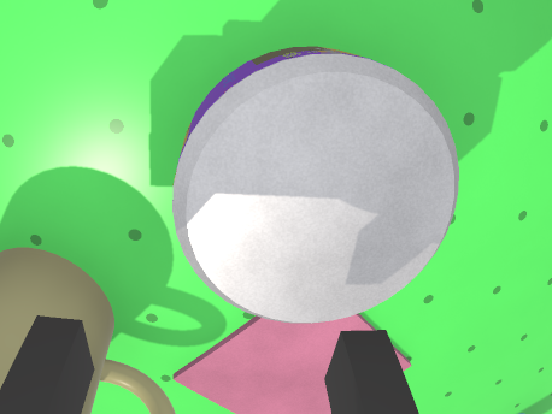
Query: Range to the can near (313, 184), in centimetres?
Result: Measured from the camera, the can near (313, 184) is 10.2 centimetres away.
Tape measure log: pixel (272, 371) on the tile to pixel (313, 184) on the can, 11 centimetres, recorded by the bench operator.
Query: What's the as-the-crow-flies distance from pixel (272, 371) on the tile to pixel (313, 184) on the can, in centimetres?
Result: The direct distance between pixel (272, 371) on the tile and pixel (313, 184) on the can works out to 11 centimetres.
